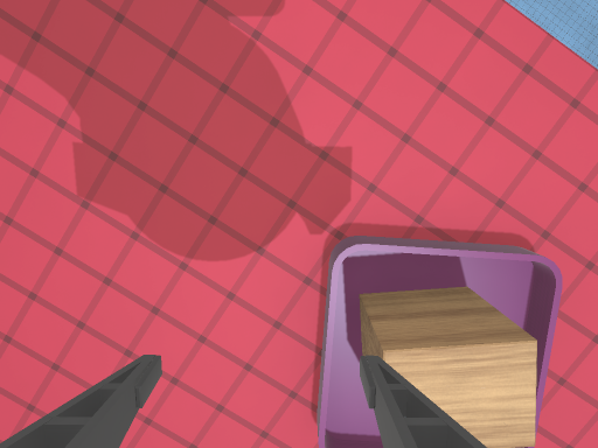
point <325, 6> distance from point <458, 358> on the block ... 16 cm.
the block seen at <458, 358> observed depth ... 15 cm.
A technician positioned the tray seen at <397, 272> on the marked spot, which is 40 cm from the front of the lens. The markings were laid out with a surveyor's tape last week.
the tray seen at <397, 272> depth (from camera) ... 40 cm.
